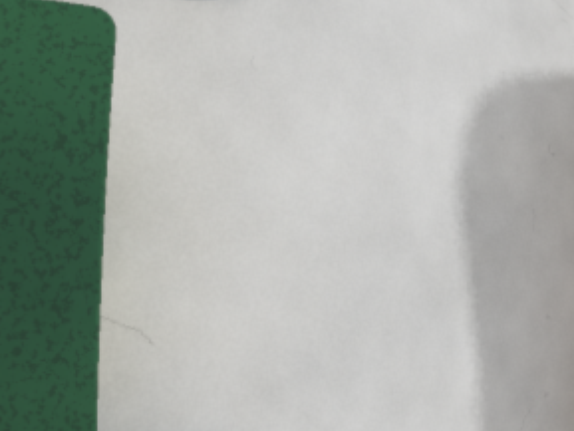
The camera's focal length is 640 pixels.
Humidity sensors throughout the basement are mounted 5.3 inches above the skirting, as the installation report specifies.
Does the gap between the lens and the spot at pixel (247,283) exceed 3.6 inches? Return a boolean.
True
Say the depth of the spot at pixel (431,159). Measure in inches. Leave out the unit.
6.9
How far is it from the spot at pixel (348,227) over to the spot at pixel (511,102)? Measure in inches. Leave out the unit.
3.2
